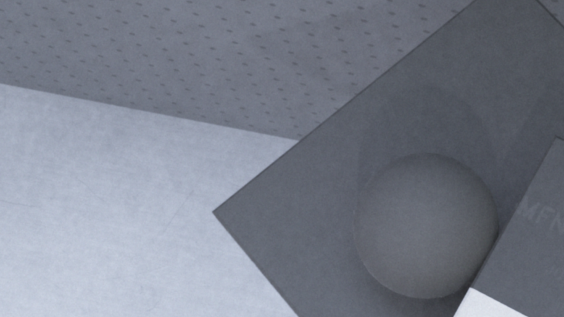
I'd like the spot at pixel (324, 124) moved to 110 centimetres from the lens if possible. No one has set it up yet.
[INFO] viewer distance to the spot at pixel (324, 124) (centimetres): 48
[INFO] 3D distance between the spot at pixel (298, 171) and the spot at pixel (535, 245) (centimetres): 7.9
